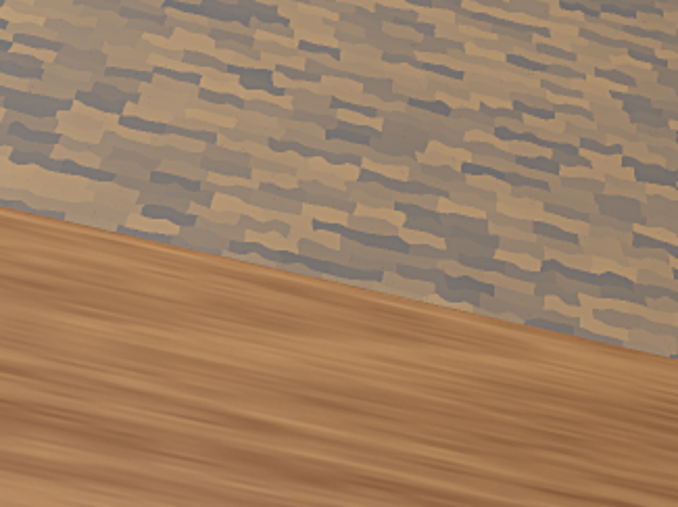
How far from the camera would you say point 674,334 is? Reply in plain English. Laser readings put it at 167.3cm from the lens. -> The distance between the lens and point 674,334 is 167.3cm.
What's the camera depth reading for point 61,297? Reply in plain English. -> Seen from the camera, point 61,297 lies at a depth of 41cm.
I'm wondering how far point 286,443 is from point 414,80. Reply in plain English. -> Straight-line distance, point 414,80 to point 286,443: 150.5cm.
